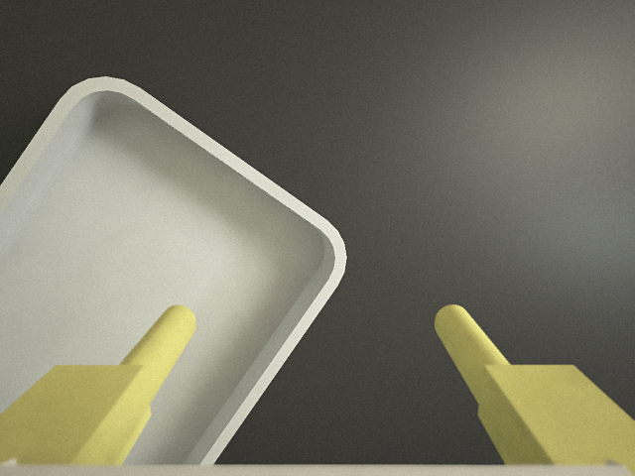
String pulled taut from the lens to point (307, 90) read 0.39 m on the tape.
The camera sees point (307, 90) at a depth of 0.39 m.
